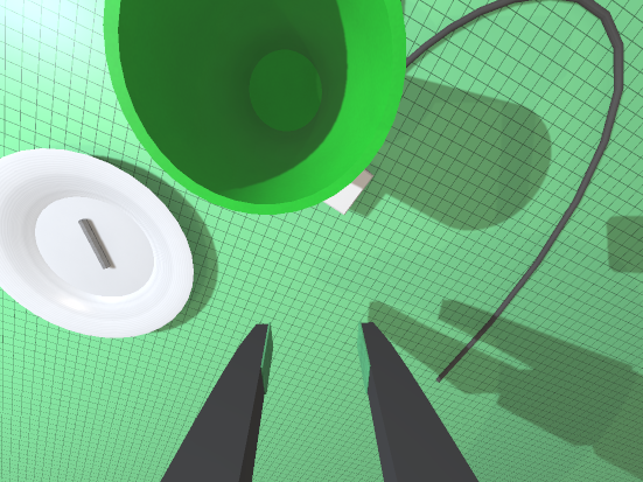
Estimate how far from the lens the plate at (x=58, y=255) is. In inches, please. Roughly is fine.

roughly 8 in

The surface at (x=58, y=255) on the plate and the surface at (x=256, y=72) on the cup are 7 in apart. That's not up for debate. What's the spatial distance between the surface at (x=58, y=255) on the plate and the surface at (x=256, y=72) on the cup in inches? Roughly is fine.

7 in

